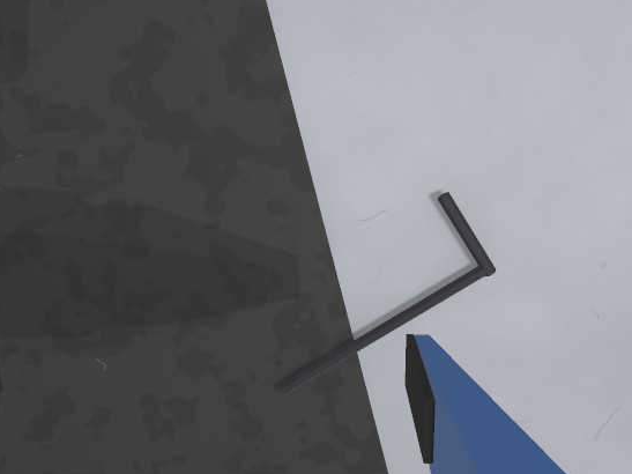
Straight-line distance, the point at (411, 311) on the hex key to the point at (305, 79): 8 cm.
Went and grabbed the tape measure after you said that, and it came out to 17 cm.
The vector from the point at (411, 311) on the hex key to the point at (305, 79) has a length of 17 cm.
